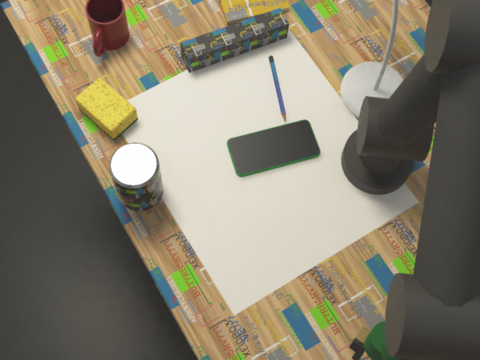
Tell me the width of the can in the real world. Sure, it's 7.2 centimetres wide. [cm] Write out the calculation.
Real span ≈ 7.2 cm (from the question)
No estimate is needed, so the answer is 7.2 cm.
